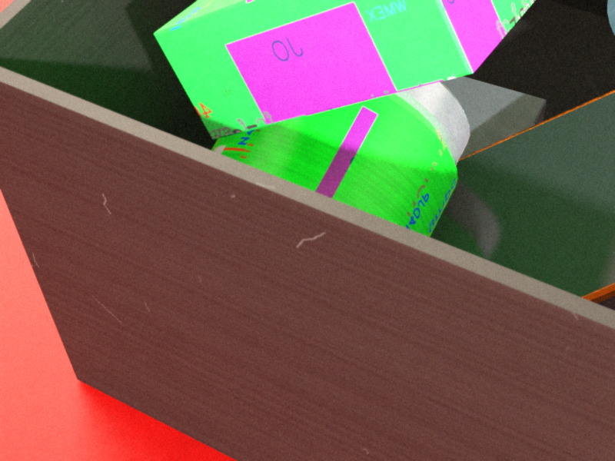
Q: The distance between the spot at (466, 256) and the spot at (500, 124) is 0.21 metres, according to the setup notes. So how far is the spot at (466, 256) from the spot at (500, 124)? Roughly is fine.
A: 0.21 metres
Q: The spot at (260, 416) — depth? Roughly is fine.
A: 0.36 metres
